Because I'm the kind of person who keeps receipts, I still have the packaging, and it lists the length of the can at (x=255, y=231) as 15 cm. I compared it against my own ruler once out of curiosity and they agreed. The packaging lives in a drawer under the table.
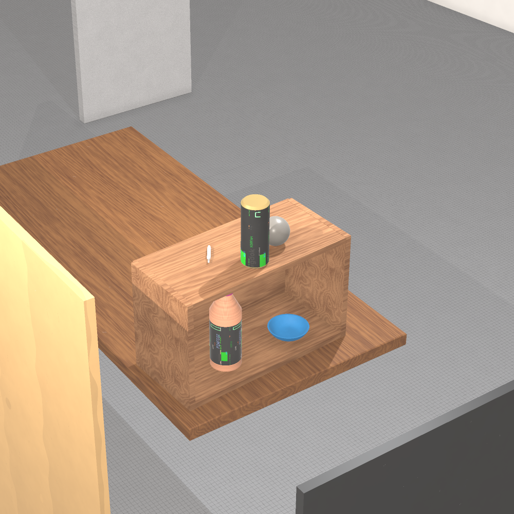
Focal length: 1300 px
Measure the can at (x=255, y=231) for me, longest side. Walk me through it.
True span = 15.0 cm, as given
There's nothing to calculate: the length is 15.0 cm.
